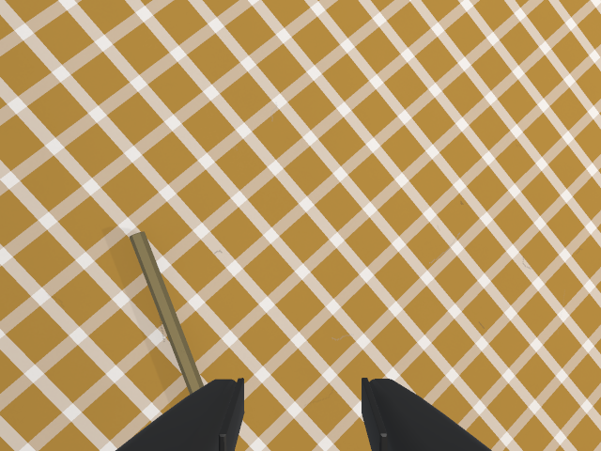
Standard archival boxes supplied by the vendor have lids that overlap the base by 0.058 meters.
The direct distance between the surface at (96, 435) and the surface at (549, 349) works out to 0.174 meters.
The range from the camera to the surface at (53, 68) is 0.158 meters.
